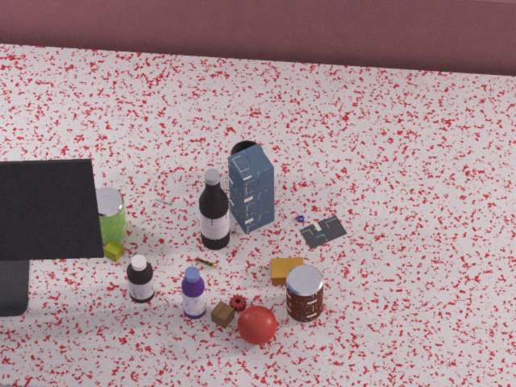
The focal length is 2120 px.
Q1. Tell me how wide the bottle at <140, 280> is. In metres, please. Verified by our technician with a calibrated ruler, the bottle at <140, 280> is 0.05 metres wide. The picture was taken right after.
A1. 0.05

